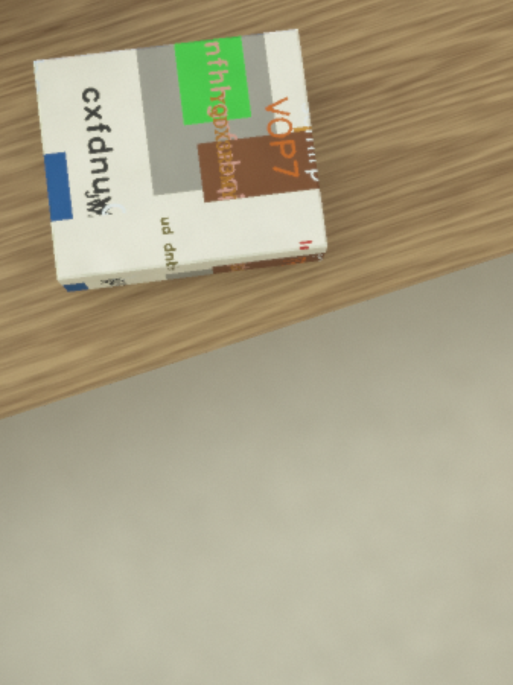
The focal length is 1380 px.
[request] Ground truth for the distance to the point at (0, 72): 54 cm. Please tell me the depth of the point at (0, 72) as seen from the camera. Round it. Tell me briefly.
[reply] Seen from the camera, the point at (0, 72) lies at a depth of 54 cm.
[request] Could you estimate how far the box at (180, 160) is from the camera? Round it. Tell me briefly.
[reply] The box at (180, 160) is at a depth of 50 cm.
